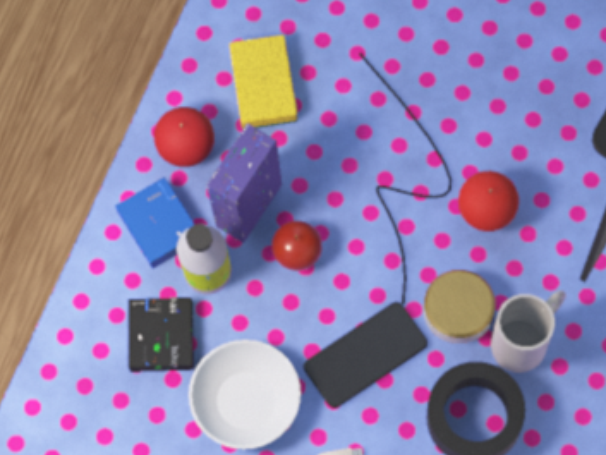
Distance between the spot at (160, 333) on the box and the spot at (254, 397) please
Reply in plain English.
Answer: Looks like 0.13 m.
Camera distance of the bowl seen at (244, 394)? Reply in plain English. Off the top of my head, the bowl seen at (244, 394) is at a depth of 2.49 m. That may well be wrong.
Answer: That's 2.44 m.
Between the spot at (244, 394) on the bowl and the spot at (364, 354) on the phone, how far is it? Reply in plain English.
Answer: Straight line: 0.15 m.
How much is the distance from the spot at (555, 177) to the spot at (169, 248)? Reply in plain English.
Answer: 0.48 m or so.
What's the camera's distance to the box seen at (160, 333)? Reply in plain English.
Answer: That's 2.44 m.
